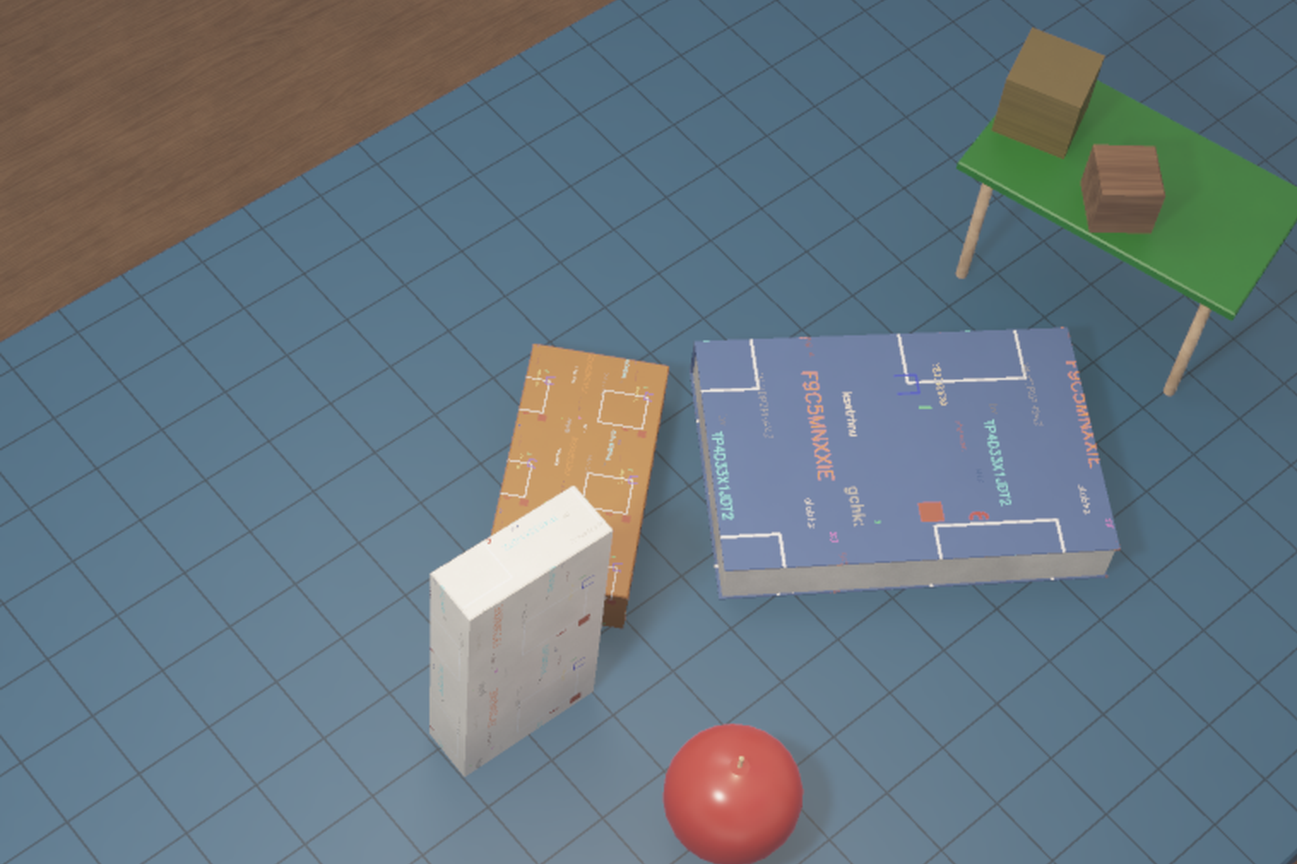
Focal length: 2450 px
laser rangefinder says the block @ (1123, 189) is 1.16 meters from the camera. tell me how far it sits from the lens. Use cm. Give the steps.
Distance from the camera ≈ 116.0 cm (your figure)
So the depth is 116.0 cm.
